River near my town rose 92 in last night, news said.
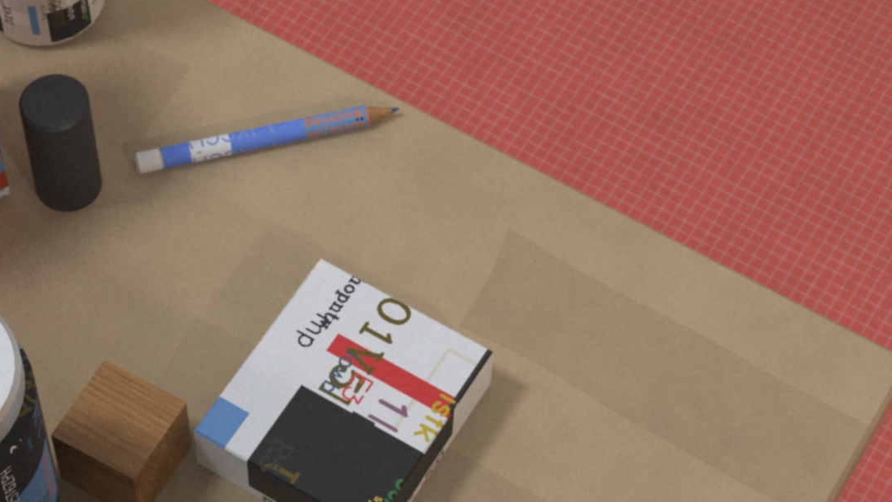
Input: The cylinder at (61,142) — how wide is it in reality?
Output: 1.1 in.
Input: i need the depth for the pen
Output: 40.2 in.
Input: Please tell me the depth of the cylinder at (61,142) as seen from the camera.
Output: 38.1 in.
